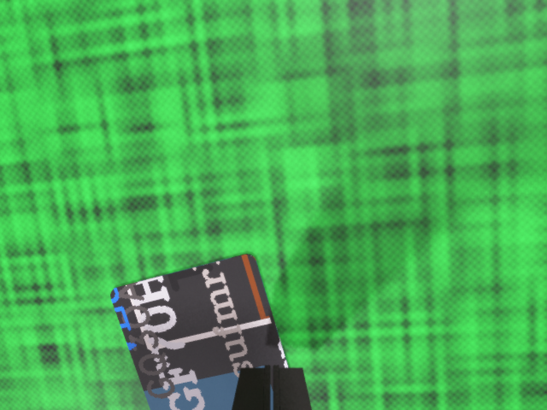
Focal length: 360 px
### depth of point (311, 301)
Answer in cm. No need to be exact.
12

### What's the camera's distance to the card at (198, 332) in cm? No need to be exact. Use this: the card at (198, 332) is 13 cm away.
13

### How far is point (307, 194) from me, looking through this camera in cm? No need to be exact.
12

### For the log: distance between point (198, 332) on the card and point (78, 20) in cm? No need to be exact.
11

